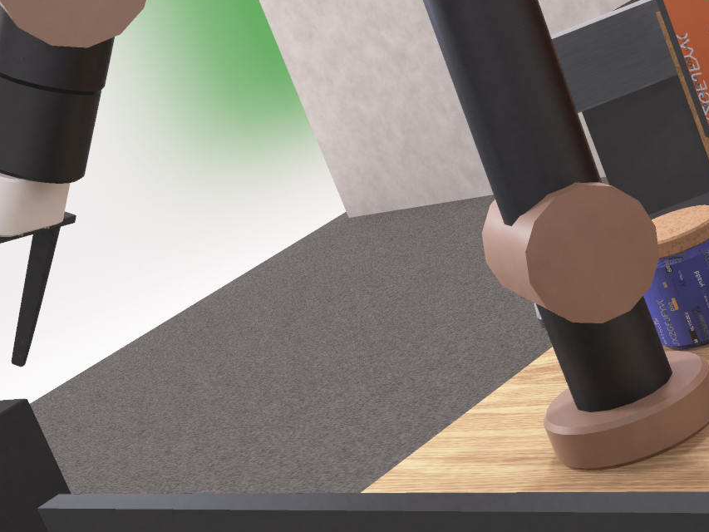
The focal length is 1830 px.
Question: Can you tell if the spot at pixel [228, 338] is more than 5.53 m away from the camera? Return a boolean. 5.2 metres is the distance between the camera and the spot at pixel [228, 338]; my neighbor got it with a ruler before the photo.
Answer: false

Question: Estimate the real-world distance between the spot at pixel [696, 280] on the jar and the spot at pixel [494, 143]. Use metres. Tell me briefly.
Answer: It comes to 0.23 m.

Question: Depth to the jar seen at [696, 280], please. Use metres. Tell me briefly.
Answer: 1.26 m from the camera.

